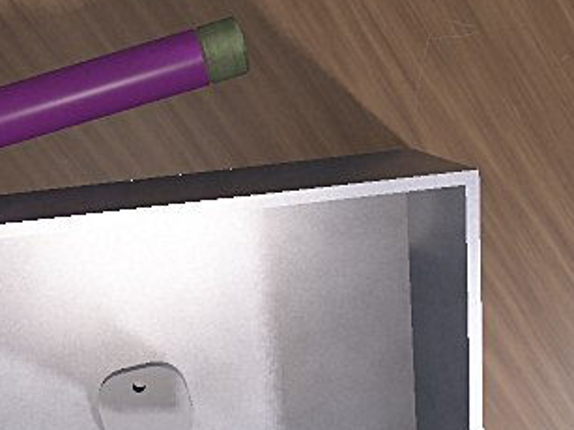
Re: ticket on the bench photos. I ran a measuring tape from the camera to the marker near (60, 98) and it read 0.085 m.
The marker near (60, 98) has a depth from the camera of 0.085 m.
